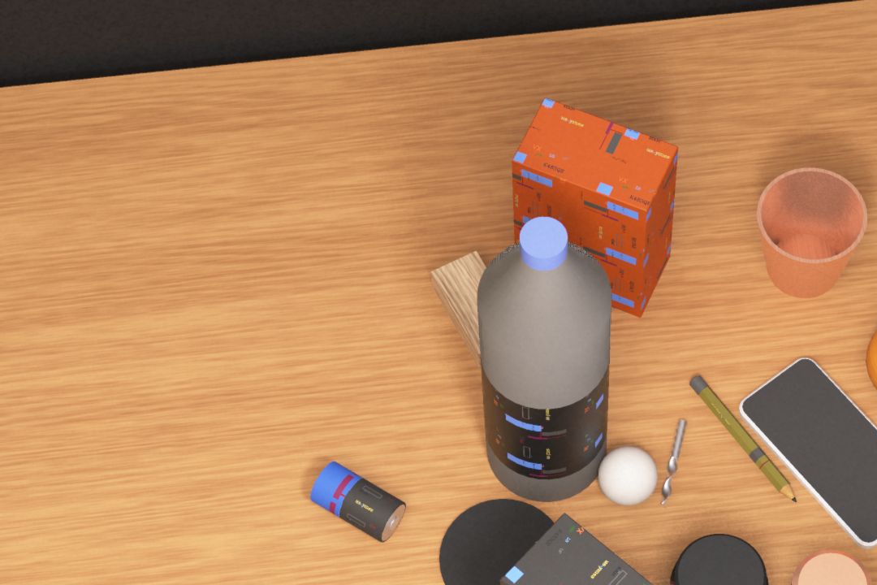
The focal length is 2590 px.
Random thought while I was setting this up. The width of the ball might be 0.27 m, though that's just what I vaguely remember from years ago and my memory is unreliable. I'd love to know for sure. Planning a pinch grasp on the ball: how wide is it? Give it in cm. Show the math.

Depth ≈ 184.2 cm
Endpoints: (598, 476), (657, 476)
Size in the image = 657 - 598 = 59 px
Physical size = depth · size in the image / focal length = 184.2 · 59 / 2590 = 4.2 cm
